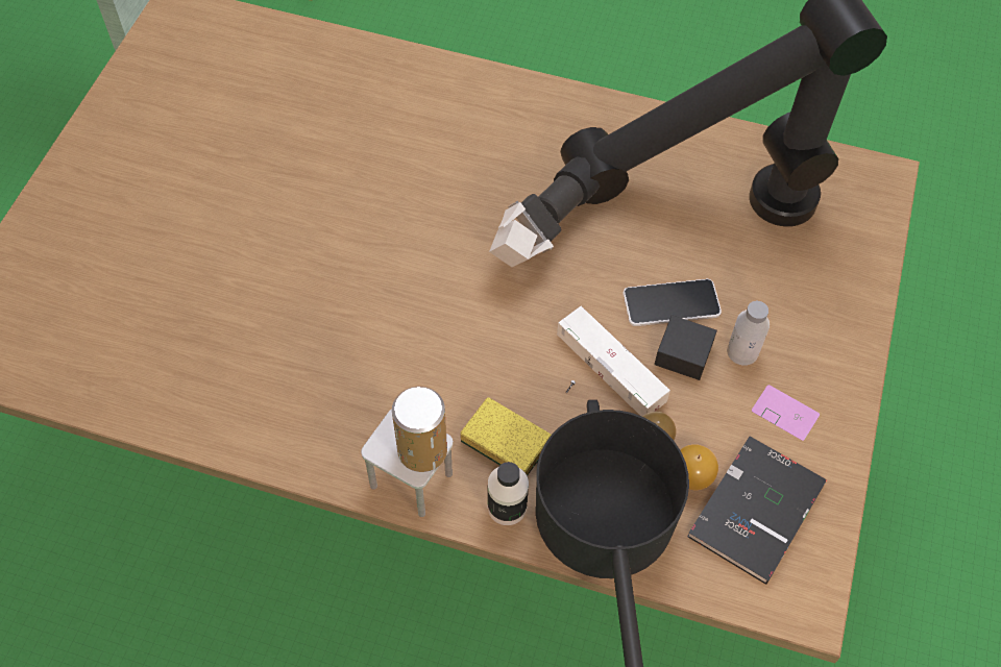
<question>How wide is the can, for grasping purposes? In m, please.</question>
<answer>approximately 0.06 m</answer>
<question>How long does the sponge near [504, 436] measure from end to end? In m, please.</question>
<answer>approximately 0.11 m</answer>
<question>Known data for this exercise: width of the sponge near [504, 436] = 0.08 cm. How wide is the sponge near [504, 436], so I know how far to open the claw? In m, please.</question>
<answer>Roughly 0.08 m. The 0.08 cm figure must have the wrong number or unit.</answer>
